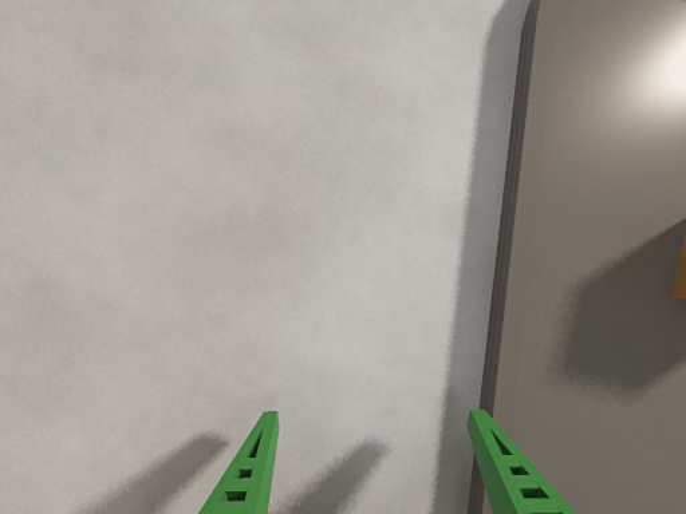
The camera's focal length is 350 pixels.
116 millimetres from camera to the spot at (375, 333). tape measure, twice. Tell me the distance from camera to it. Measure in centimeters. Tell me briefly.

You said it's 11.6 cm.

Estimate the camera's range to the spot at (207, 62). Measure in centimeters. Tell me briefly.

It's 11.3 cm away.

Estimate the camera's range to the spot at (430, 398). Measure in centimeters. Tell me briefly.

Depth: 11.7 cm.

